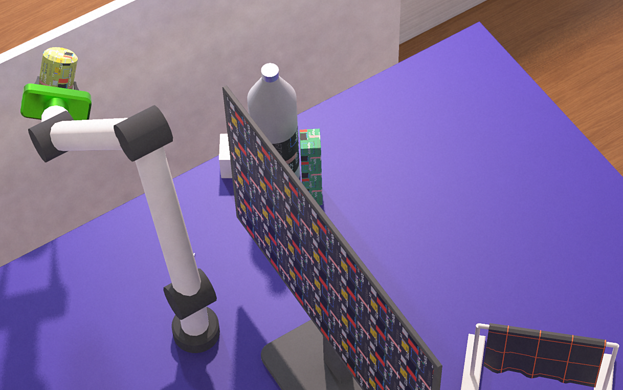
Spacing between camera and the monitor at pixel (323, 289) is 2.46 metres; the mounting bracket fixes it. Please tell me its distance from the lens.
2.46 metres
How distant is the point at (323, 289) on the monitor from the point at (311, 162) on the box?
around 0.39 metres
